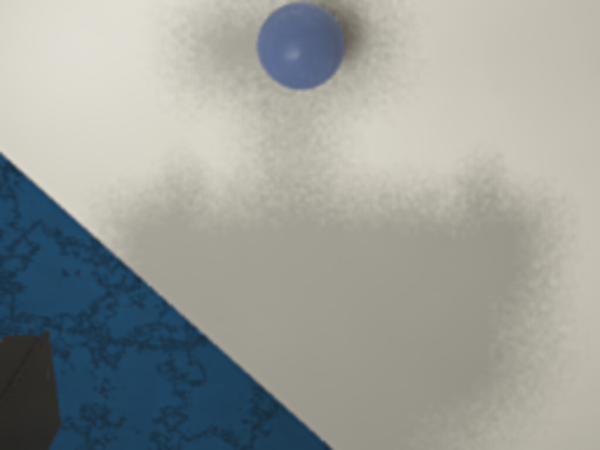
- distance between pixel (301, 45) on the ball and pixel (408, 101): 3 inches
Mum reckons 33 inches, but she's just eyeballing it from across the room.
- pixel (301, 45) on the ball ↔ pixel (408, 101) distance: 3 inches
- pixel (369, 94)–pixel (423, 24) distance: 1.7 inches
